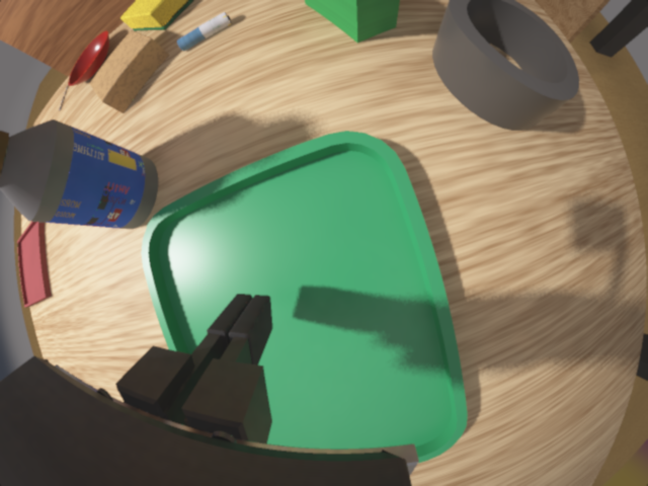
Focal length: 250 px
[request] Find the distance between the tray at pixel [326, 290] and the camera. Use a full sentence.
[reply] The camera depth at the tray at pixel [326, 290] is 137 mm.
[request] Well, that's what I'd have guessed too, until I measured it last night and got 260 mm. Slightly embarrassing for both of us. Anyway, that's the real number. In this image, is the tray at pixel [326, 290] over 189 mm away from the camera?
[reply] yep
